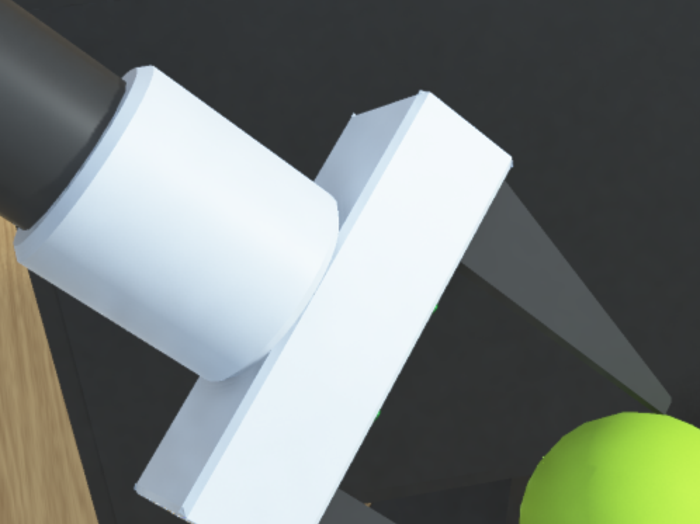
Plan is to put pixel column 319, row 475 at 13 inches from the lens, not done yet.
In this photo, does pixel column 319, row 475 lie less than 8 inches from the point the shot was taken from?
Nope.

